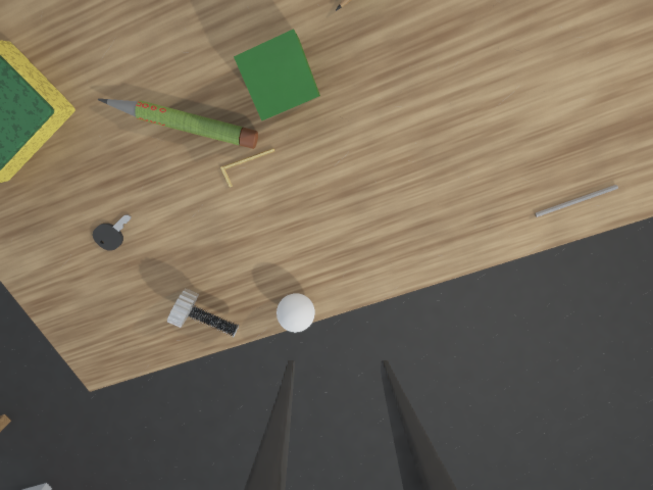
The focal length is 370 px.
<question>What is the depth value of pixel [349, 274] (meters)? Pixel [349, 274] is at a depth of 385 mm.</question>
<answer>0.385 m.</answer>
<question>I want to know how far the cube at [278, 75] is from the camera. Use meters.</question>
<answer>0.269 m.</answer>
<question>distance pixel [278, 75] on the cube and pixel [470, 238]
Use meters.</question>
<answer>0.238 m.</answer>
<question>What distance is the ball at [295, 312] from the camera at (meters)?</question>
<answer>0.361 m.</answer>
